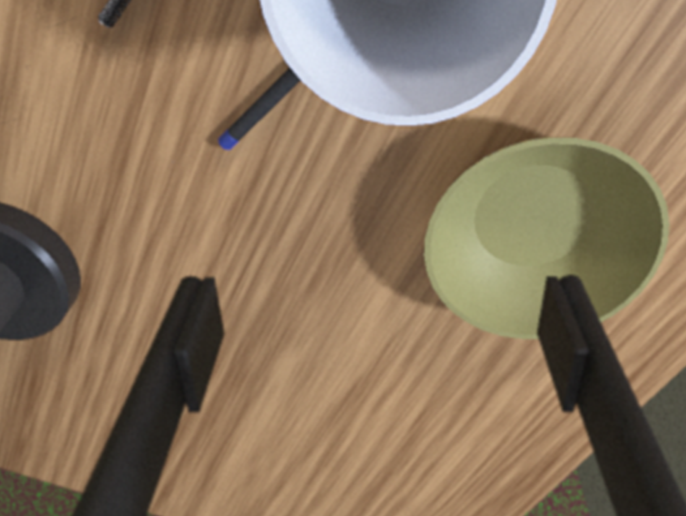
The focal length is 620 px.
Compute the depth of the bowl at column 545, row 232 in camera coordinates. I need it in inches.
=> 13.2
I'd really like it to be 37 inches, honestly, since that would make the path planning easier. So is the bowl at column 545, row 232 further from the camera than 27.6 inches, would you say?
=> No
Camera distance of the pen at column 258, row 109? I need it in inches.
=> 11.9
